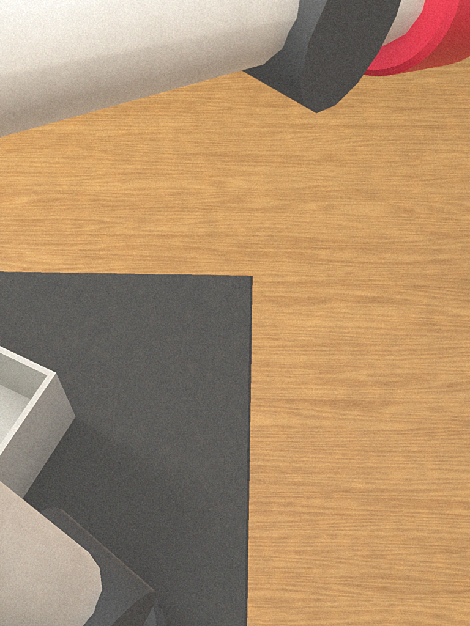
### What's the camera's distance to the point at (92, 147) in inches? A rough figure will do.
78 in.

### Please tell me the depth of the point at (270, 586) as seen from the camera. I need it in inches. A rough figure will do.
57 in.

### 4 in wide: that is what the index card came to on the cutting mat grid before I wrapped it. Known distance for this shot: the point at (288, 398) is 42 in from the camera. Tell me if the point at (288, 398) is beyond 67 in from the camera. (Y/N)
N.

